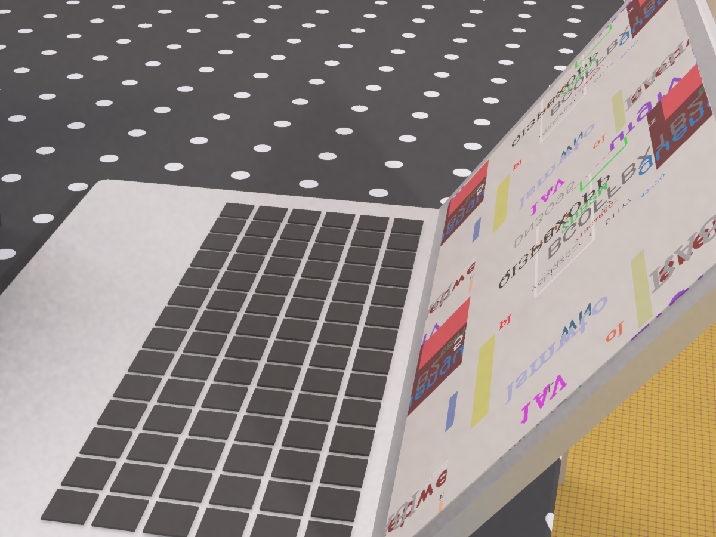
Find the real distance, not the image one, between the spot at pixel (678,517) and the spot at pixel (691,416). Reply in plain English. They're about 22.1 cm apart.
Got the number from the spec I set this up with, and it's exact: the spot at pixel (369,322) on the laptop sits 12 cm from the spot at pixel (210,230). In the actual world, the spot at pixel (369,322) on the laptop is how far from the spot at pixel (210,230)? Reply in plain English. It comes to 12 cm.
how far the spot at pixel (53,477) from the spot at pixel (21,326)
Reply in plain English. I get 11 cm.
